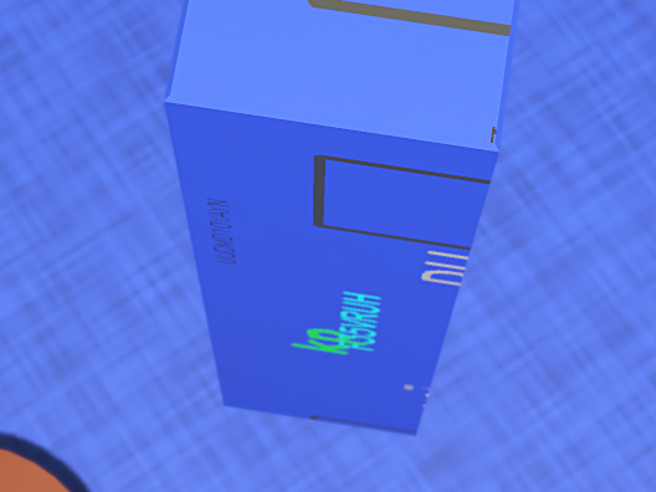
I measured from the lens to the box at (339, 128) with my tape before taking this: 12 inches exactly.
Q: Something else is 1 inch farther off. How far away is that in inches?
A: 13 inches
